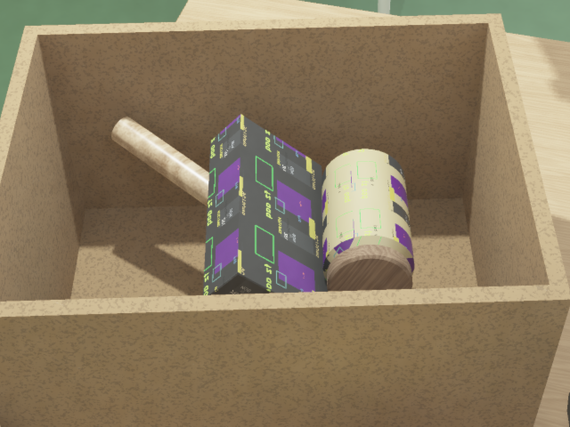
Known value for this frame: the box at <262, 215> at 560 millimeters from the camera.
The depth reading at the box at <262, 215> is 560 millimeters.
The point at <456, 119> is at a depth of 662 millimeters.
